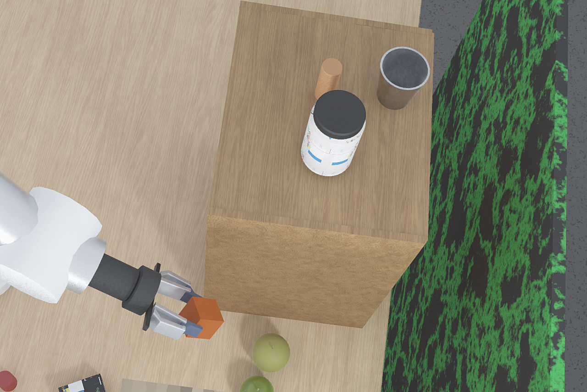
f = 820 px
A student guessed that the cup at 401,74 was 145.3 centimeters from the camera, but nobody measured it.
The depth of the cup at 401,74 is 124 centimeters.
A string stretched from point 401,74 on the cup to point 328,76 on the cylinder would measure 13.7 centimeters.
